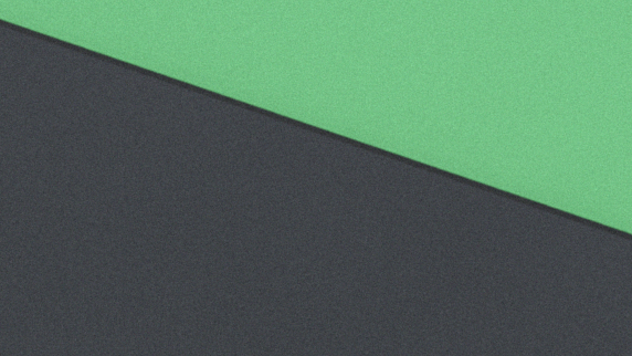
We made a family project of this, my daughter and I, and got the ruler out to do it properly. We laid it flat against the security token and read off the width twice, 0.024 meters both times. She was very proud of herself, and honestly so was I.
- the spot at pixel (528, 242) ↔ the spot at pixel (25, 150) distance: 0.07 meters
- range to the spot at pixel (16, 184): 0.69 meters
